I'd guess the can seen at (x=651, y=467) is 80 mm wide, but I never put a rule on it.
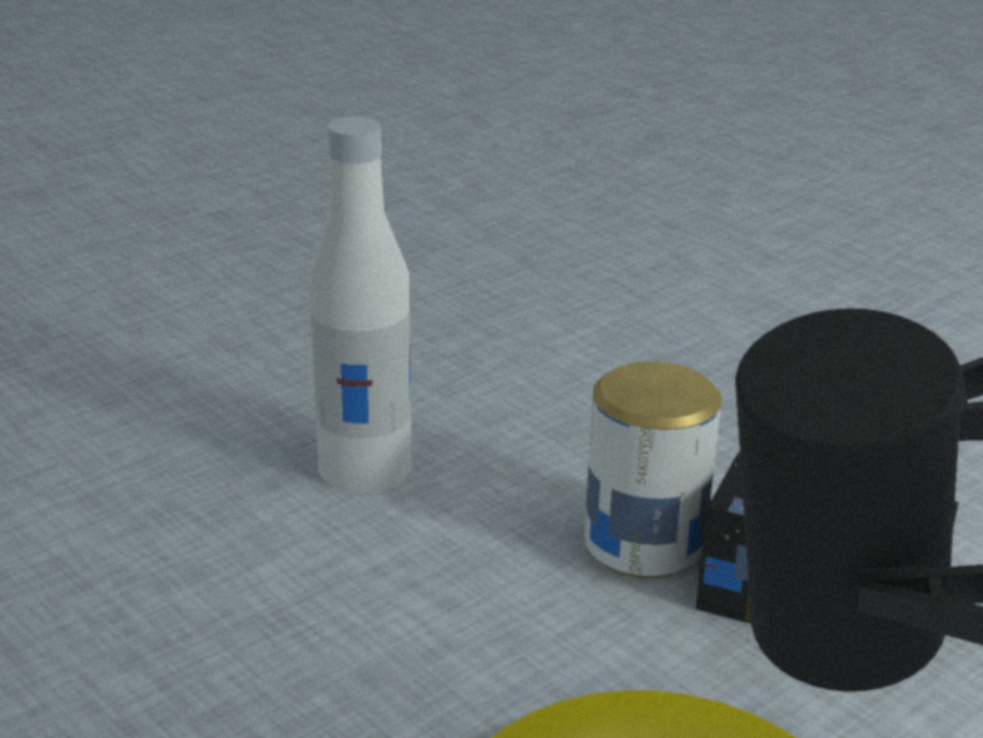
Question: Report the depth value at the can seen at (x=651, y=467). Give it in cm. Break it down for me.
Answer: Real size ≈ 7.1 cm
Edge pixels: (588, 465), (712, 473)
Apparent size = √((712 − 588)² + (473 − 465)²) = 124 px
Focal length ≈ 1560 px
Depth = focal length × real size / apparent size = 1560 × 7.1 / 124 = 89.3 cm
